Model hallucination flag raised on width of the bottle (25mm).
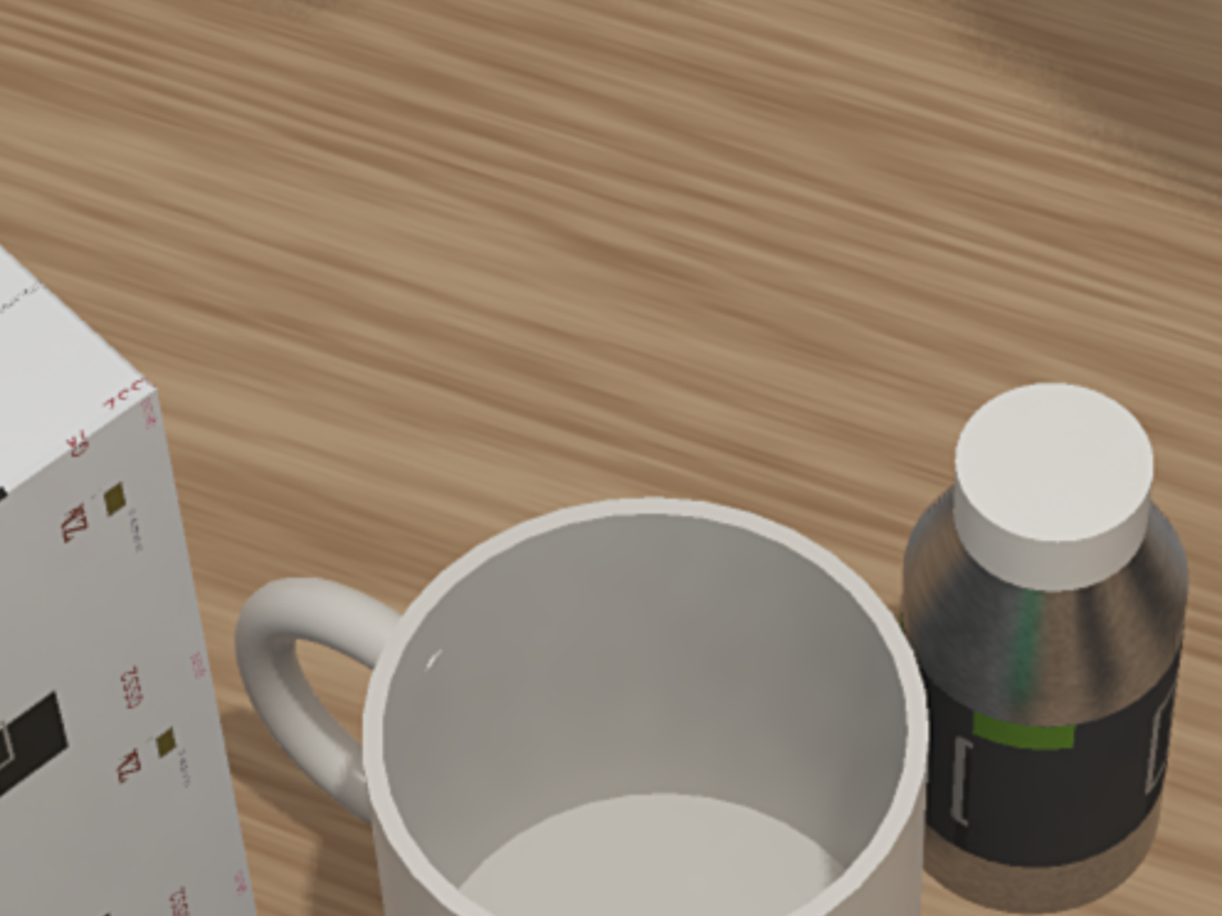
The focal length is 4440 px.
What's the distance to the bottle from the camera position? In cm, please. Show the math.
Real size: about 4.3 cm
Edge pixels: (903, 635), (1178, 662)
Size in the image = sqrt((1178 - 903)^2 + (662 - 635)^2) = 276 px
Distance from the camera = focal length * real size / size in the image = 4440 * 4.3 / 276 = 69.2 cm
